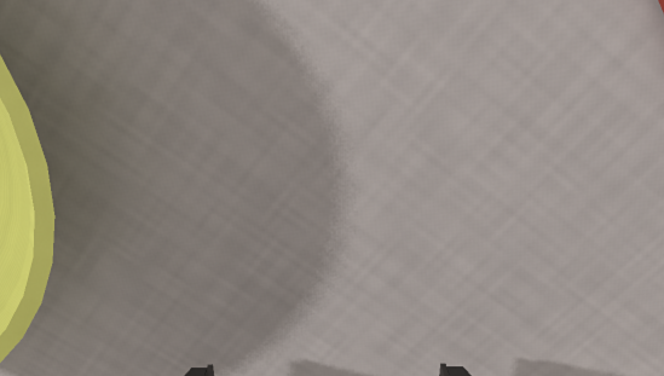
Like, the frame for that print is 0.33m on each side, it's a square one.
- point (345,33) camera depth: 0.1m.
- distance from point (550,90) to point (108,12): 0.07m.
